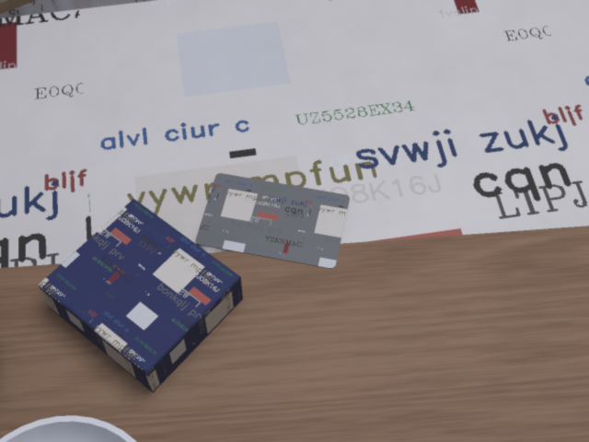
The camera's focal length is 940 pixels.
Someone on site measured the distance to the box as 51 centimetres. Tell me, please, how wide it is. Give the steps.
Distance from the camera ≈ 51.0 cm (given)
Endpoints: (85, 242), (202, 340)
Size in the image = √((202 - 85)² + (340 - 242)²) = 153 px
Real size = distance from the camera × size in the image / focal length = 51.0 × 153 / 940 = 8.3 cm
